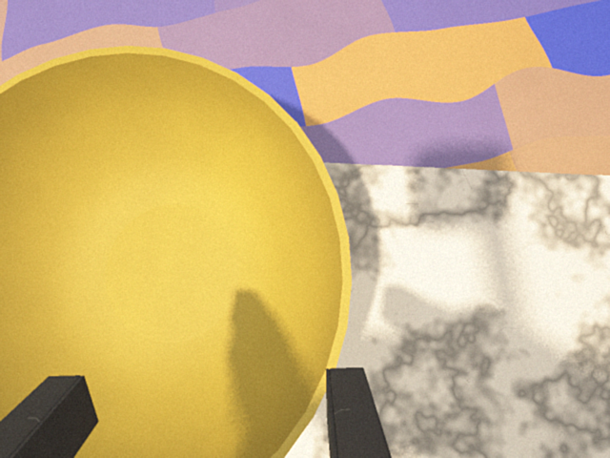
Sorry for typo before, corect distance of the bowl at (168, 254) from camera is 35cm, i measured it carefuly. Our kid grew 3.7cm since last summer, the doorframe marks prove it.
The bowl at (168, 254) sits 35cm from the camera.
